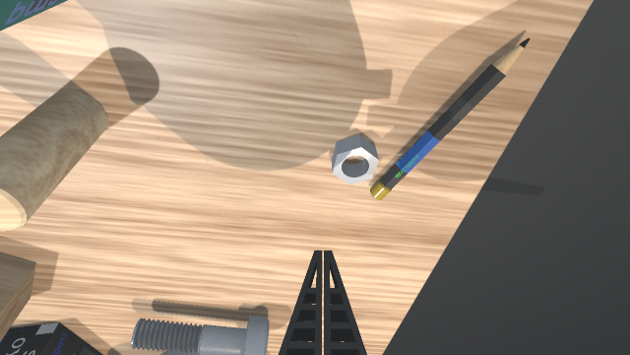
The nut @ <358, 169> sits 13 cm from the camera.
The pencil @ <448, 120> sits 11 cm from the camera.
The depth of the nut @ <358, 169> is 13 cm.
